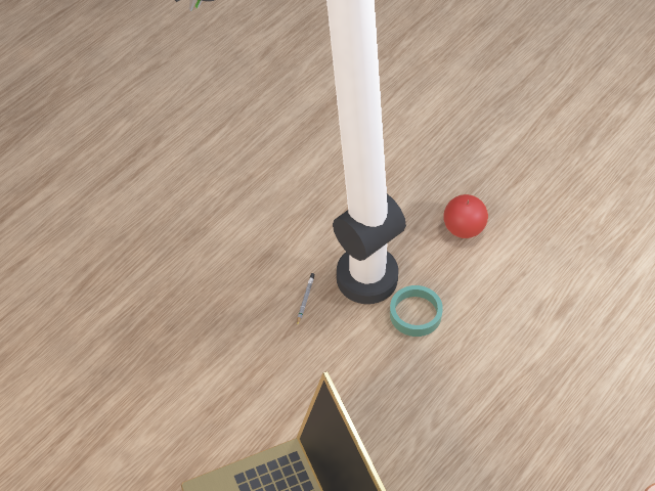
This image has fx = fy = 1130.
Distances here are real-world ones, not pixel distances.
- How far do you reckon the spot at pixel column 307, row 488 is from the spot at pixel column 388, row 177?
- I get 0.68 metres.
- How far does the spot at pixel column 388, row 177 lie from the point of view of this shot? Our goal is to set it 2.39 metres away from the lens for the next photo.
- Estimated at 2.23 metres.
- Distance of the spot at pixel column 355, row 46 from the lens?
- It's roughly 1.62 metres from the lens.
